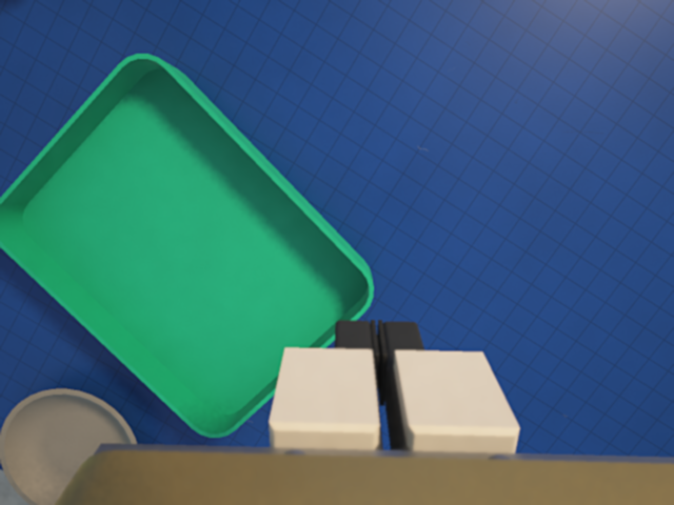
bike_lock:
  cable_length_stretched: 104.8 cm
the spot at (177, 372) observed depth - 25.3 cm
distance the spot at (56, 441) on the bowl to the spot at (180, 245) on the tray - 13.5 cm
